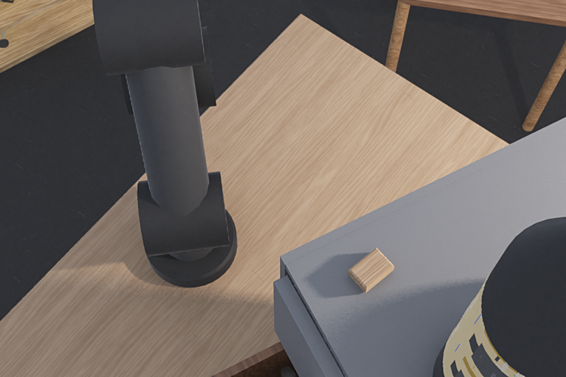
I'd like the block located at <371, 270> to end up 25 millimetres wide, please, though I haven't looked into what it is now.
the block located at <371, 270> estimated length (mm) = 28
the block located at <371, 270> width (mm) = 19
